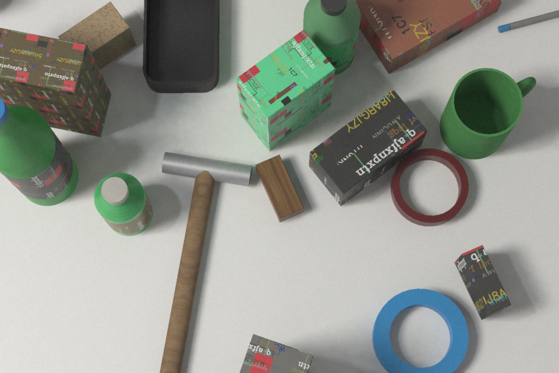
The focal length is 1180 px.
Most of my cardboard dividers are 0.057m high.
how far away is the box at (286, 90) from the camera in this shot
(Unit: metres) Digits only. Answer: 1.35
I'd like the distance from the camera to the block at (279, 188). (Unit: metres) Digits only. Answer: 1.46
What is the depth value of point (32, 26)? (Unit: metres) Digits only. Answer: 1.54
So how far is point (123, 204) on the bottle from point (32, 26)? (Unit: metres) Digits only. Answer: 0.32
